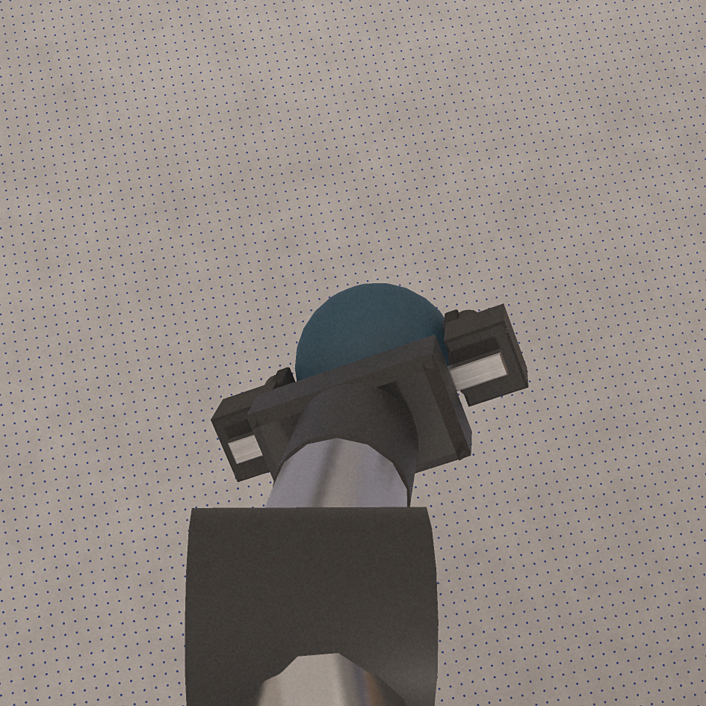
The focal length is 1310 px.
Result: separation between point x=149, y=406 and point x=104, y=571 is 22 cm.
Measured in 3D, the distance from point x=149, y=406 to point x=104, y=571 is 22 cm.
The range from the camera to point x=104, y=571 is 162 cm.
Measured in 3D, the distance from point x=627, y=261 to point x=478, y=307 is 22 cm.
